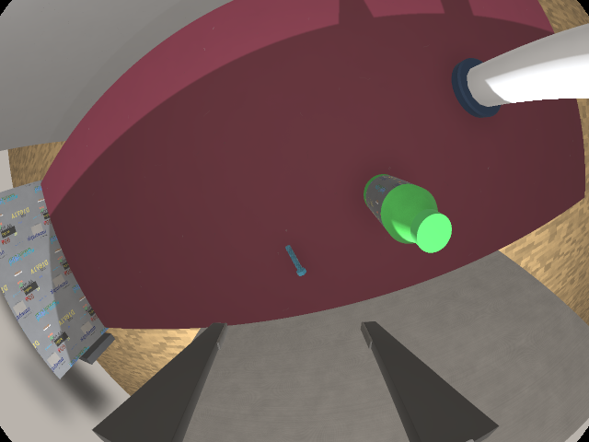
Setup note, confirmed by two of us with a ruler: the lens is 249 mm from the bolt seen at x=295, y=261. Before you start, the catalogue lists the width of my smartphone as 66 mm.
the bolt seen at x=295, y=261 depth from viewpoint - 249 mm
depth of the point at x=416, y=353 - 398 mm
